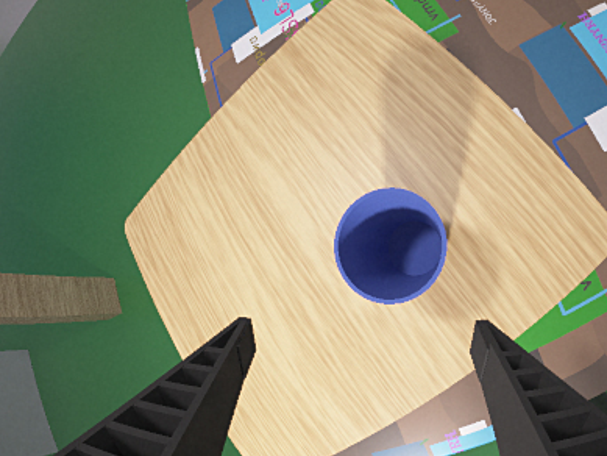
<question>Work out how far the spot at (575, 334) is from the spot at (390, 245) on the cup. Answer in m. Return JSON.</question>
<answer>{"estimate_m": 0.177}</answer>
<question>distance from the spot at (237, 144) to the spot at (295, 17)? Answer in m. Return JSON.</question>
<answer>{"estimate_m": 0.162}</answer>
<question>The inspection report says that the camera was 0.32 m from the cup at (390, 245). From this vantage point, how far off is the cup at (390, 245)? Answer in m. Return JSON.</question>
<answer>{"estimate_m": 0.32}</answer>
